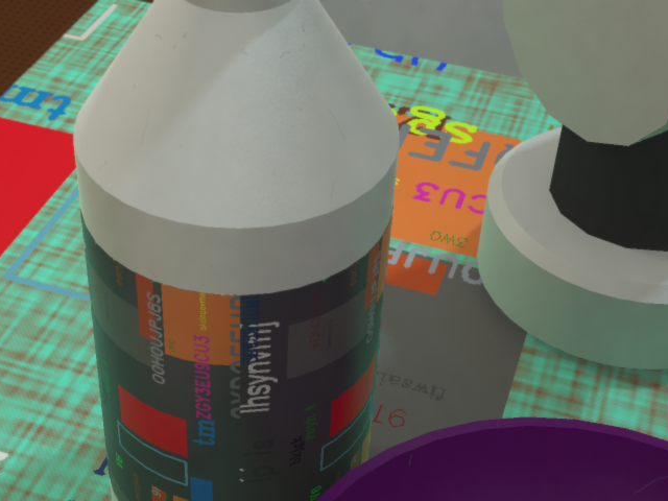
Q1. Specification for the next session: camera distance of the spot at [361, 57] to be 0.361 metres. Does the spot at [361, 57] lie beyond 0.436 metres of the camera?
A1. Yes.

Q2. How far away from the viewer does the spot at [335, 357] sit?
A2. 0.266 metres.

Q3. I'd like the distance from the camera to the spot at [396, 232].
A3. 0.427 metres.

